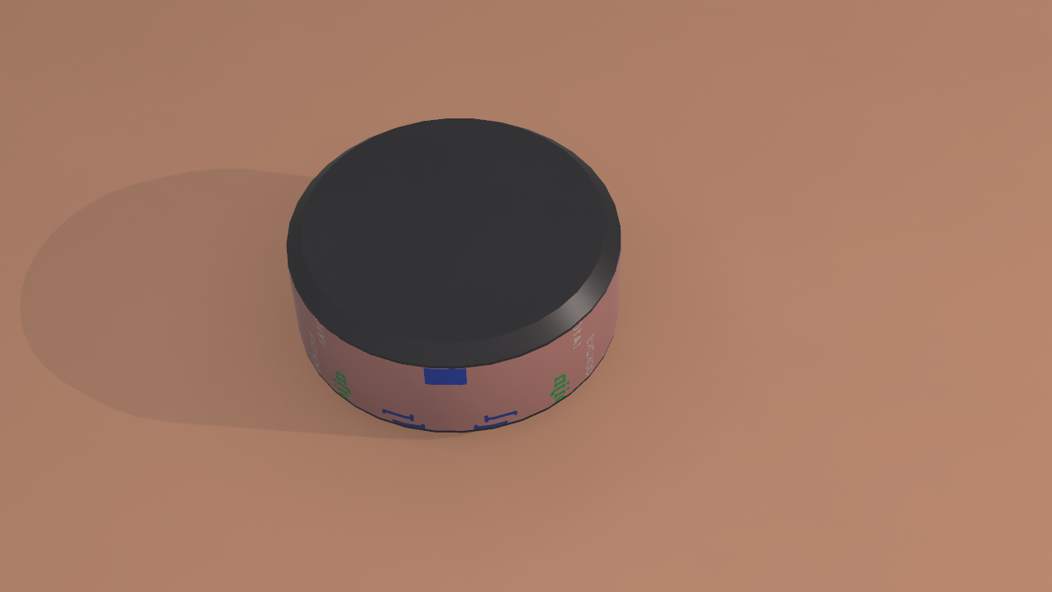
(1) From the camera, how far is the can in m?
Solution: 0.427
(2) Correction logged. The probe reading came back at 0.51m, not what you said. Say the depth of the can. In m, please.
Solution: 0.51
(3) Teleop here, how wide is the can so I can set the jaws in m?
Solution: 0.098
